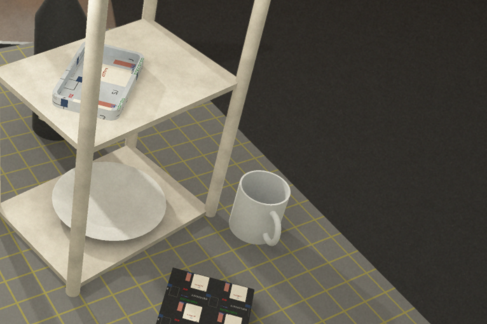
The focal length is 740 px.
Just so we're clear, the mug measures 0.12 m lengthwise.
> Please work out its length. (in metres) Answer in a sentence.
The longest visible dimension of the mug is 0.12 m.
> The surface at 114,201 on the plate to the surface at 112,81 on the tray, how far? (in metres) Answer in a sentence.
A string stretched from the surface at 114,201 on the plate to the surface at 112,81 on the tray would measure 0.263 m.
